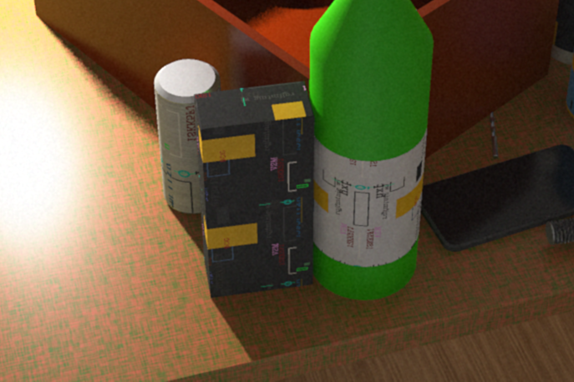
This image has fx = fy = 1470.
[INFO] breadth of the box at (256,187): 8.6 centimetres.
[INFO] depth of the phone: 124.2 centimetres.
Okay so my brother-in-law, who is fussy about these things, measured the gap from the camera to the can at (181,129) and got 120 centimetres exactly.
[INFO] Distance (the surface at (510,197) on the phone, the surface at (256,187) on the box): 26.2 centimetres.
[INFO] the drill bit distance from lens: 132.4 centimetres.
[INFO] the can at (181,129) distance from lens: 120 centimetres.
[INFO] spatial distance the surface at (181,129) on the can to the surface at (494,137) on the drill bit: 30.3 centimetres.
